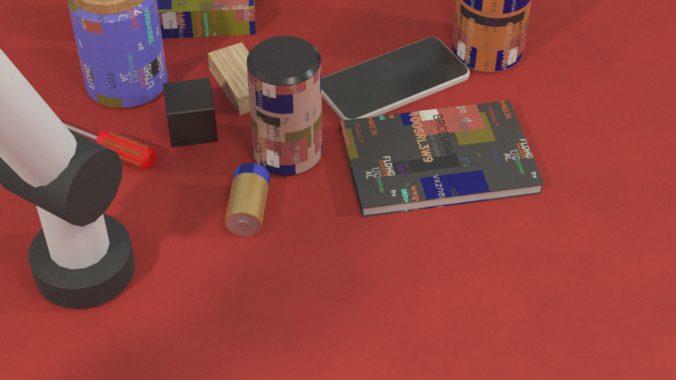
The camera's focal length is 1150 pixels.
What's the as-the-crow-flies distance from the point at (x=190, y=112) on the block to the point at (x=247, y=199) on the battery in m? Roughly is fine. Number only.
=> 0.12
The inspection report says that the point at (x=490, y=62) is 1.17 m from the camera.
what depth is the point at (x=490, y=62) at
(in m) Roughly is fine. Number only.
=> 1.17
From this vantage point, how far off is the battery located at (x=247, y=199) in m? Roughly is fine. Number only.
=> 1.02
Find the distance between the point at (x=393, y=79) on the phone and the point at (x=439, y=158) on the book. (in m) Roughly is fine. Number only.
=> 0.12
